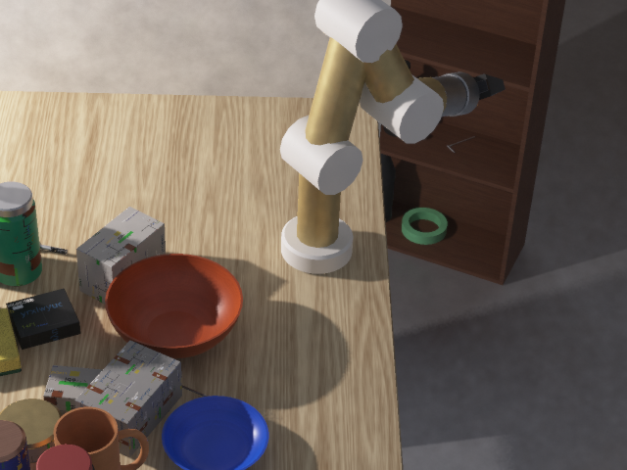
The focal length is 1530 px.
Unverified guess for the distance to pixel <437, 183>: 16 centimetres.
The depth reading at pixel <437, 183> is 361 centimetres.
